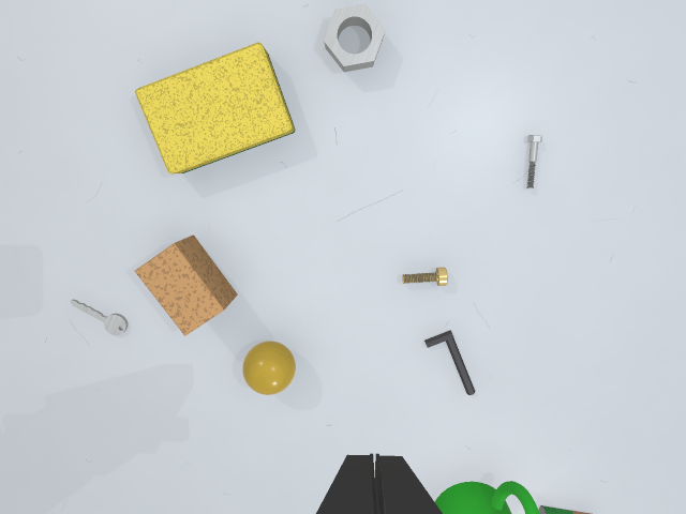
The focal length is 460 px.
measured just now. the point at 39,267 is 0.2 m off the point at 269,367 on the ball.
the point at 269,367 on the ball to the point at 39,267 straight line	0.2 m
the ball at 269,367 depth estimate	0.33 m
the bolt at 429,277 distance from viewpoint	0.35 m
